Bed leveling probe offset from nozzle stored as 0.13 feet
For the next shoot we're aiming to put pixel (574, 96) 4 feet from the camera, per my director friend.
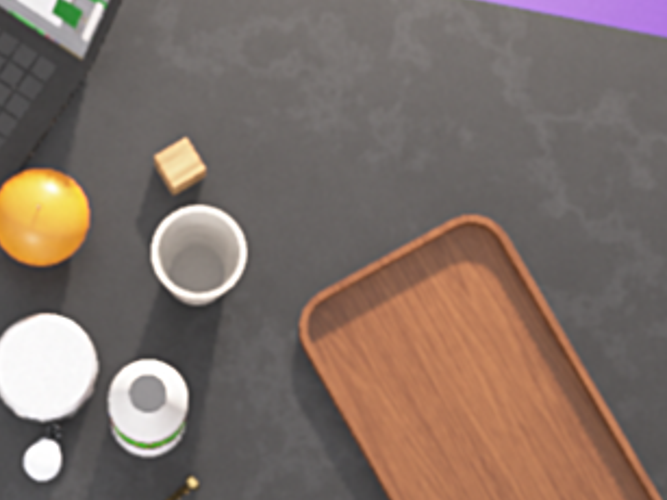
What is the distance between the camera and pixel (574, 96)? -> The camera is 7.8 feet from pixel (574, 96).
